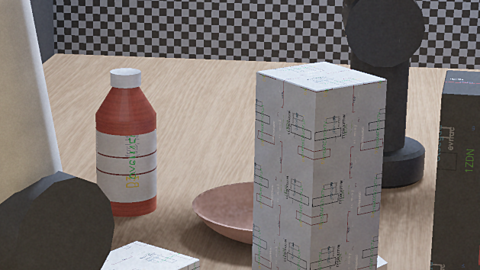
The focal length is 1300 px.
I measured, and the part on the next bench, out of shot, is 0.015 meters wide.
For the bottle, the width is 0.058 meters.
